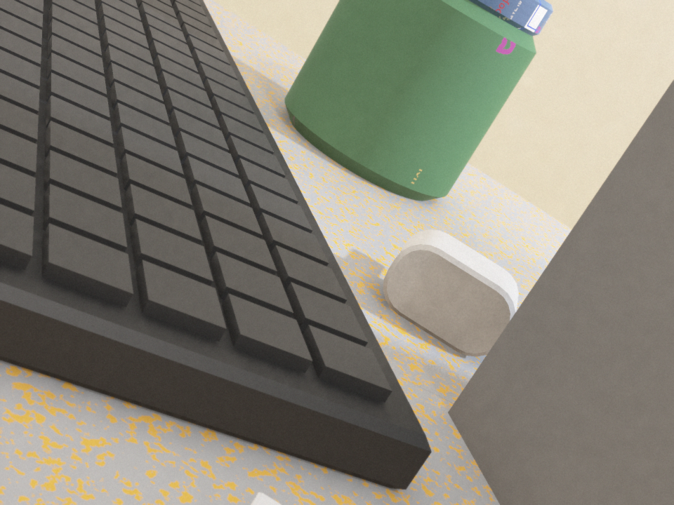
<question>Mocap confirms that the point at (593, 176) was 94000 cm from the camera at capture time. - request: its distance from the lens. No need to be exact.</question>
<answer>94000 cm can't be right. It looks like about 342 cm.</answer>
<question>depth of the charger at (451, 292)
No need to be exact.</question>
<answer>Roughly 30 cm.</answer>
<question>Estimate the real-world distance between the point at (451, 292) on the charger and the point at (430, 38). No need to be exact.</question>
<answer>14 cm</answer>
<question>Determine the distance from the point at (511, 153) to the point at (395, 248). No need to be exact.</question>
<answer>It's about 323 cm.</answer>
